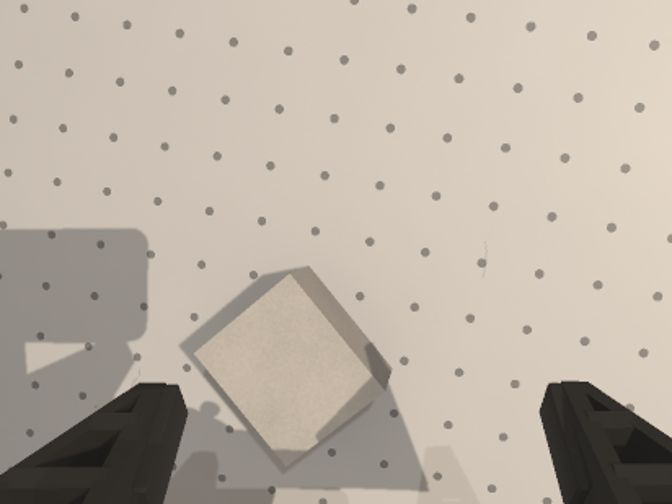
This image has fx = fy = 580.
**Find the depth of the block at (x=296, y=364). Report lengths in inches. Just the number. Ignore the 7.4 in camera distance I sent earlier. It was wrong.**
6

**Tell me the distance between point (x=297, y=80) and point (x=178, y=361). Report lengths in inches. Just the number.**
3.6

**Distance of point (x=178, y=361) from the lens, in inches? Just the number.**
7.2

